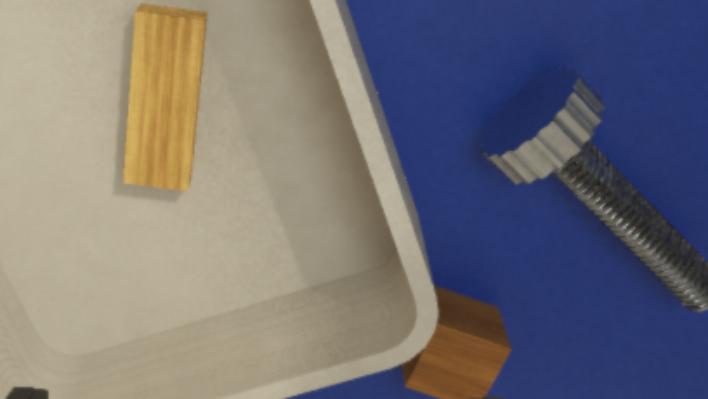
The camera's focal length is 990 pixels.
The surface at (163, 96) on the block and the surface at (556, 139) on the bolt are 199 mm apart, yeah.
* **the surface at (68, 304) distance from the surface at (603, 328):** 319 mm
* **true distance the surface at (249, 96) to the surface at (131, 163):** 73 mm
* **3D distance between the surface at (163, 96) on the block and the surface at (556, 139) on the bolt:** 199 mm
